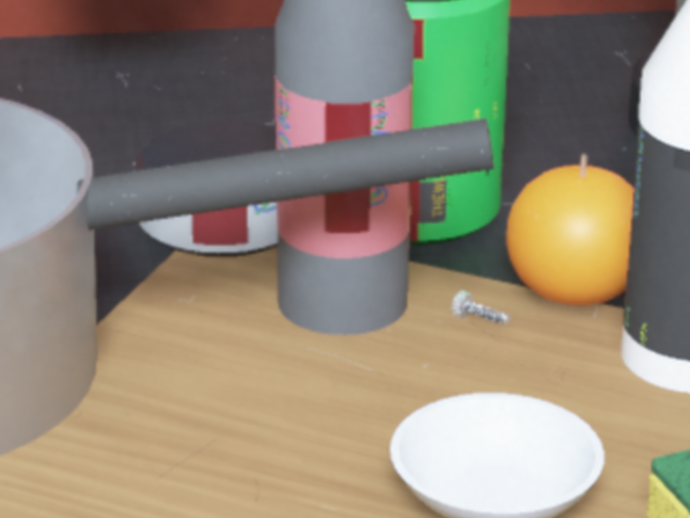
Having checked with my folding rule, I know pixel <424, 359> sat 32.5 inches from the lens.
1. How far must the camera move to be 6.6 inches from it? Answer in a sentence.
That comes to 25.9 inches.
